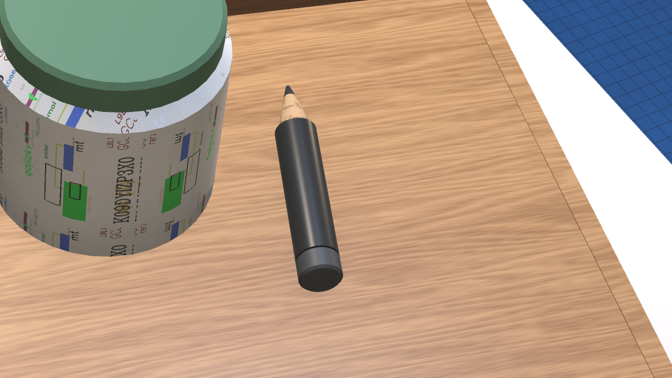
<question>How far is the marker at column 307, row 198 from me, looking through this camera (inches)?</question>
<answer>26.1 in</answer>
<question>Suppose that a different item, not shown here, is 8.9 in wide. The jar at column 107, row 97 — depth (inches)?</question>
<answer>23 in</answer>
